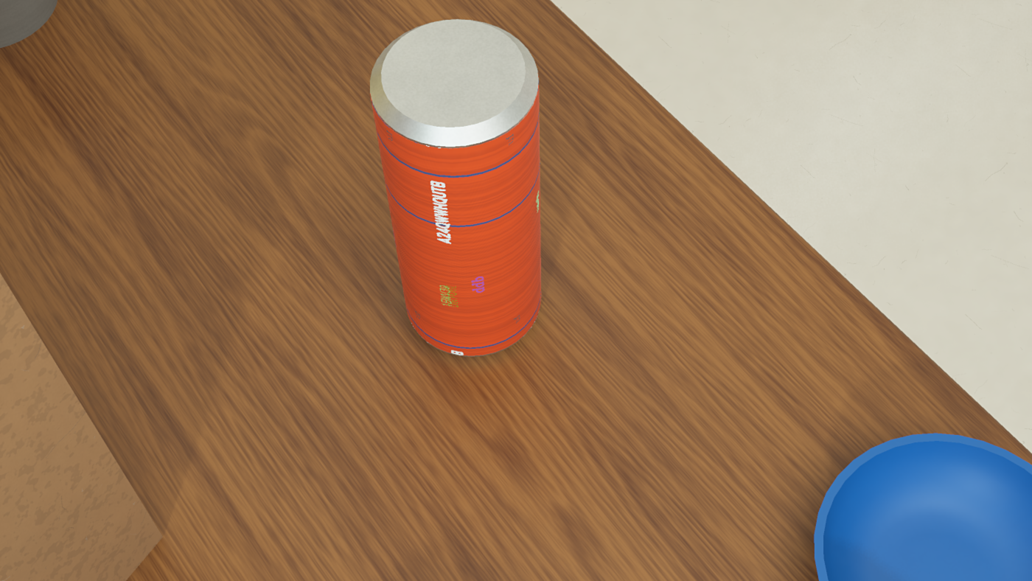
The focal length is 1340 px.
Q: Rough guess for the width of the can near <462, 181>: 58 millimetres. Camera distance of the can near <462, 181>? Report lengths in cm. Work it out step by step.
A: Actual size ≈ 5.1 cm
Edges: (386, 190), (540, 186)
Apparent size = sqrt((540 - 386)^2 + (190 - 186)^2) = 154 px
Depth = focal length * actual size / apparent size = 1340 * 5.1 / 154 = 44.4 cm
